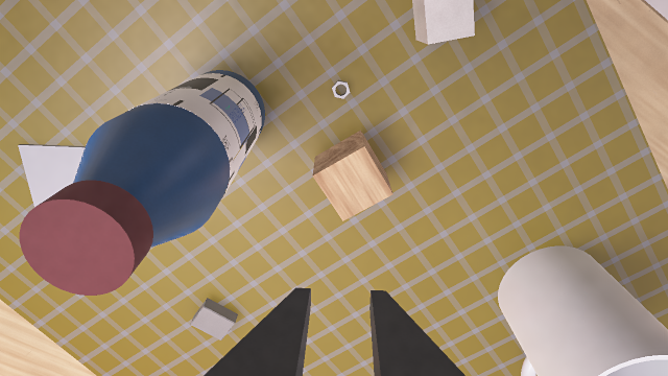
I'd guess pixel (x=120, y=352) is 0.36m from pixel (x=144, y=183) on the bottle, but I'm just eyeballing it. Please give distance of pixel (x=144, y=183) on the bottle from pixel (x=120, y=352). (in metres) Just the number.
0.277
